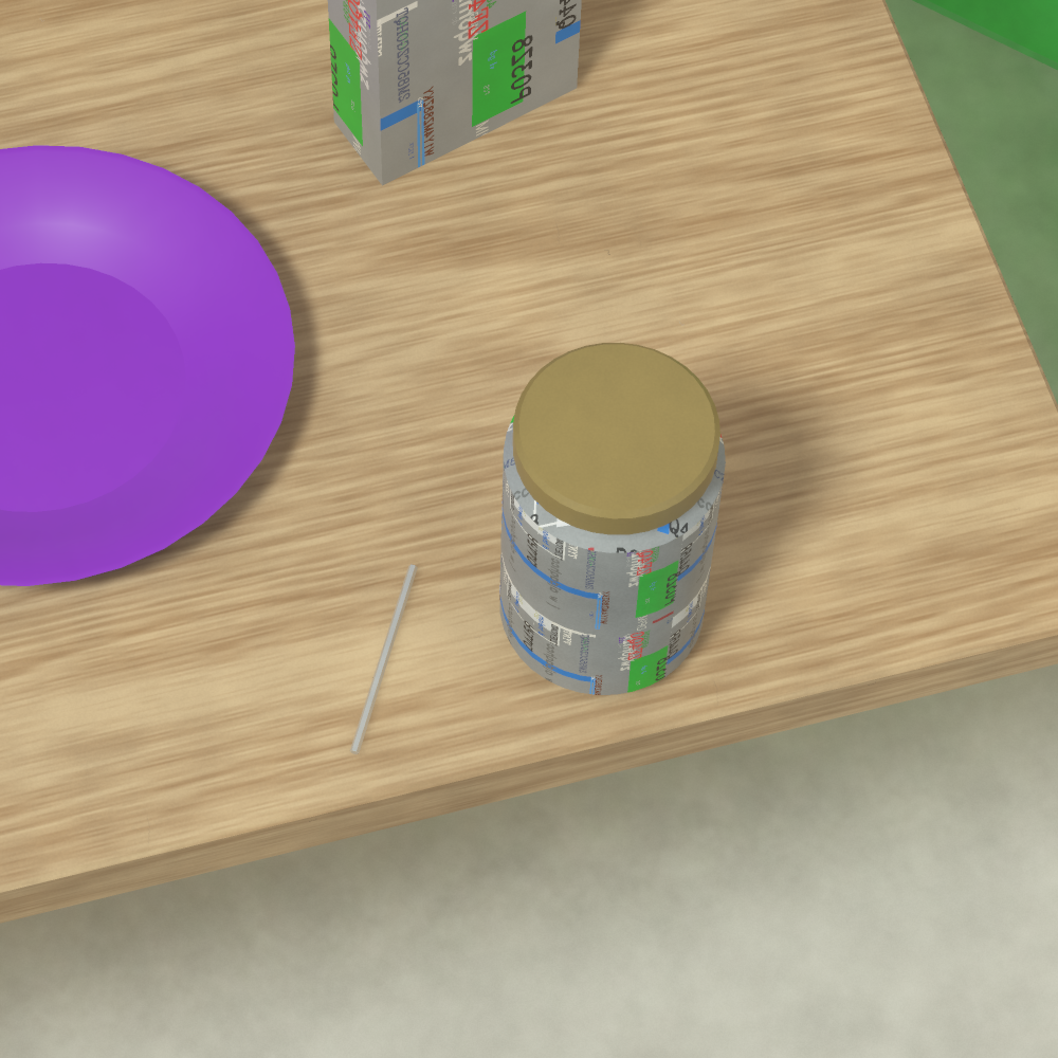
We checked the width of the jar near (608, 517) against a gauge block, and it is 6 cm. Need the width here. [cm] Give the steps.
Actual size = 6.0 cm, as given
So the width is 6.0 cm.
